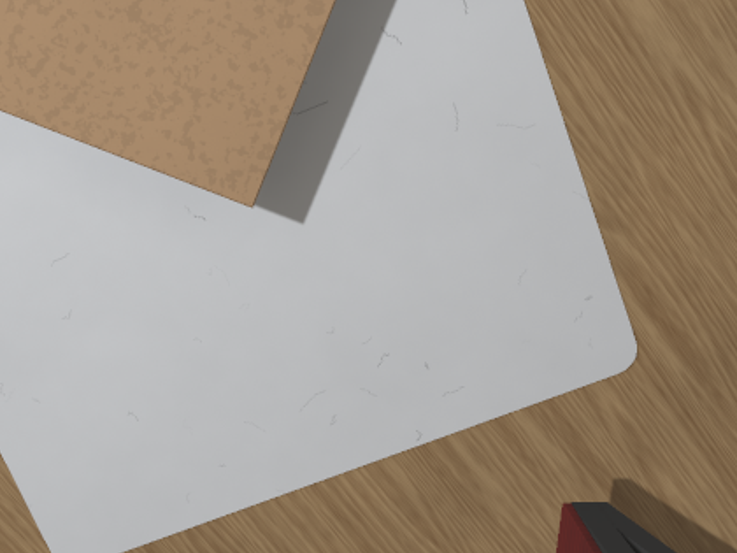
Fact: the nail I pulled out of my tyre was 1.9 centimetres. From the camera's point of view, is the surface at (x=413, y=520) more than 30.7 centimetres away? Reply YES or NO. YES
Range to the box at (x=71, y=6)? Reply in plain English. Looks like 36.1 centimetres.
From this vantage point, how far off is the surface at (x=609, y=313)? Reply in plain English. About 46.5 centimetres from the camera.
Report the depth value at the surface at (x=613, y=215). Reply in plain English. Roughly 45.3 centimetres.
